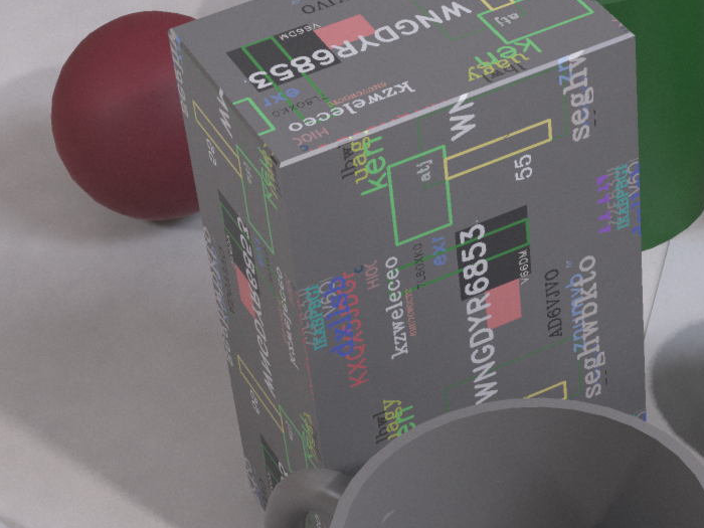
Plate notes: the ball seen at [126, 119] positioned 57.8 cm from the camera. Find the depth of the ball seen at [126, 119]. 57.8 cm.
